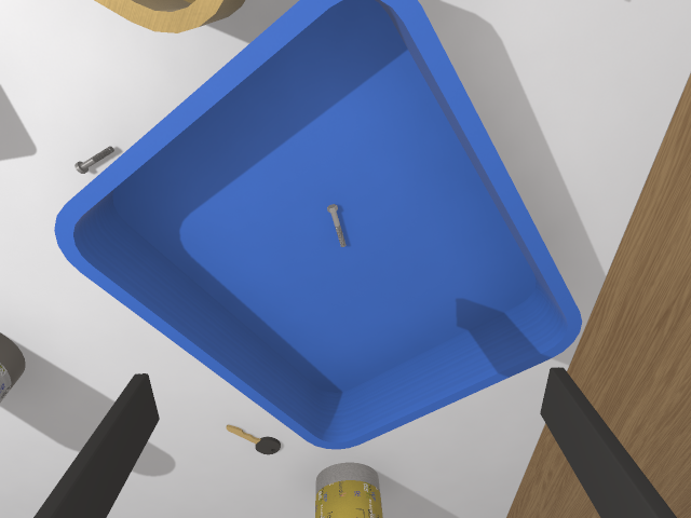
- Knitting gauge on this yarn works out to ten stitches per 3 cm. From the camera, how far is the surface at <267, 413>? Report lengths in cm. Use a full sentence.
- The surface at <267, 413> has a depth from the camera of 30.9 cm.
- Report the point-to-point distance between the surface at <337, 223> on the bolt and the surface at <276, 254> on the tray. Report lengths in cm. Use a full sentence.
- In the real scene, the surface at <337, 223> on the bolt and the surface at <276, 254> on the tray are separated by 3.9 cm, point to point.
